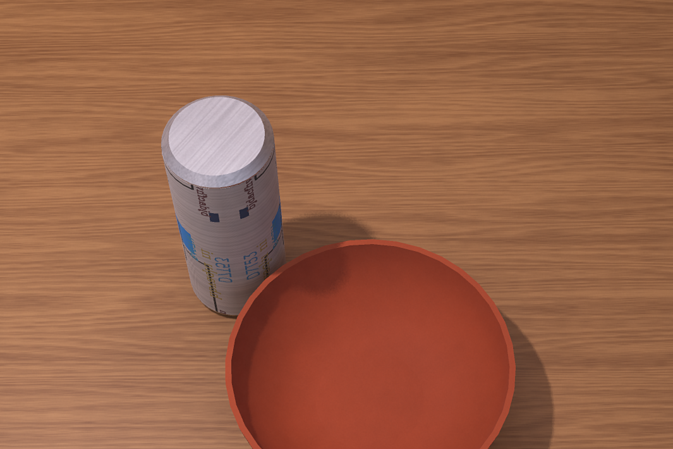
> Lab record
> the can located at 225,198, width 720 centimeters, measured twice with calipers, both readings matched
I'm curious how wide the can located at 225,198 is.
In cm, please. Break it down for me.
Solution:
720 centimeters can't be right, so I'll go by the picture.
Distance from the camera ≈ 64.8 cm
Edges: (176, 216), (279, 193)
Span in the image = √((279 − 176)² + (216 − 193)²) = 106 px
Focal length ≈ 1330 px
Physical span = distance from the camera × span in the image / focal length = 64.8 × 106 / 1330 = 5.2 cm
